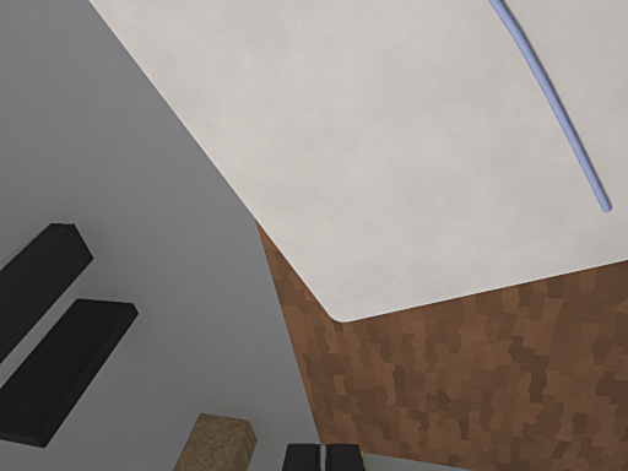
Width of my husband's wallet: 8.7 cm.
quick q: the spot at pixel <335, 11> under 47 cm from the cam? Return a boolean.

True

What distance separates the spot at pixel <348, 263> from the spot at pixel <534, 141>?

Roughly 18.9 cm

